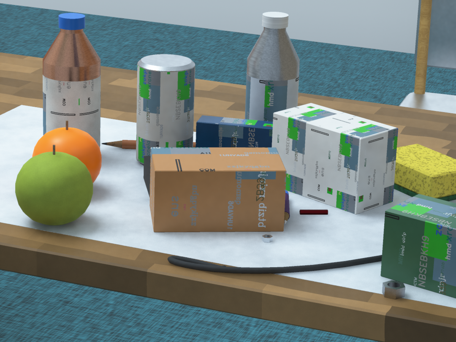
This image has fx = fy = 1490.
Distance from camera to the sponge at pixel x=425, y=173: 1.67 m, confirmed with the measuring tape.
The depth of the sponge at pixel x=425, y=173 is 1.67 m.
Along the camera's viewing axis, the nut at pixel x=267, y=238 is 1.54 m out.
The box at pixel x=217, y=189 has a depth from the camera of 1.55 m.
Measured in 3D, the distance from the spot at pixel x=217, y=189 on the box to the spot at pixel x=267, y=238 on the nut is 0.07 m.
